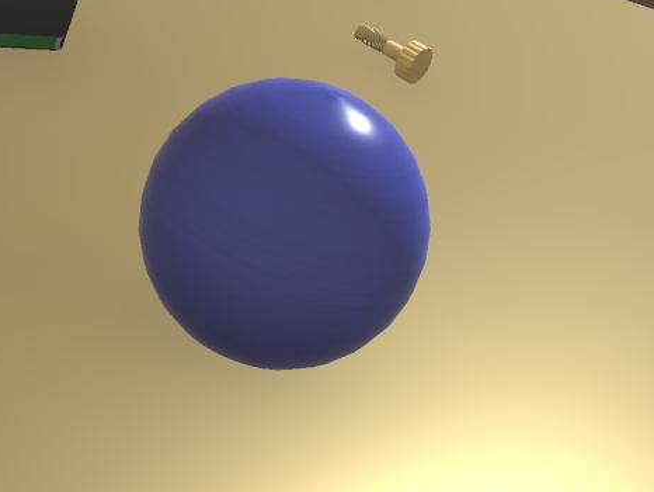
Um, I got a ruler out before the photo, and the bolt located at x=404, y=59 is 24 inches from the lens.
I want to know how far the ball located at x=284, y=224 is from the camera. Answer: 14.9 inches
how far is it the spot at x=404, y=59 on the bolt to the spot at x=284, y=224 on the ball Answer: 9.4 inches
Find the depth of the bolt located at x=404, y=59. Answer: 24 inches
